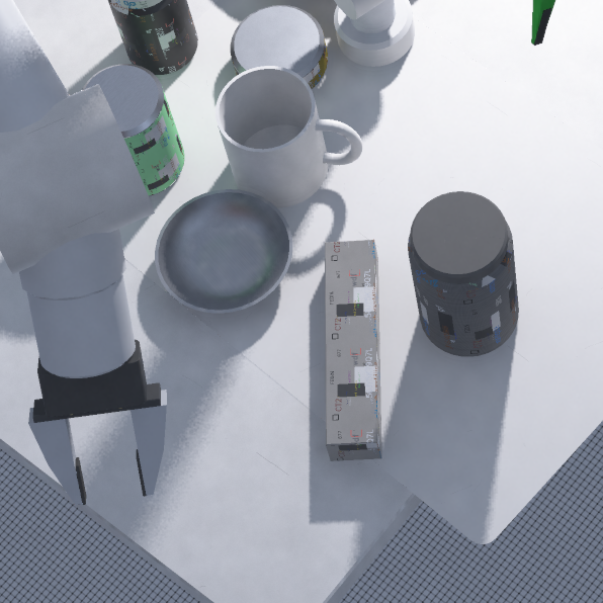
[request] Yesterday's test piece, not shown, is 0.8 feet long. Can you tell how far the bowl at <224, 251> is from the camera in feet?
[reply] 6.3 feet
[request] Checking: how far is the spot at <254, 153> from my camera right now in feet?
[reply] 6 feet
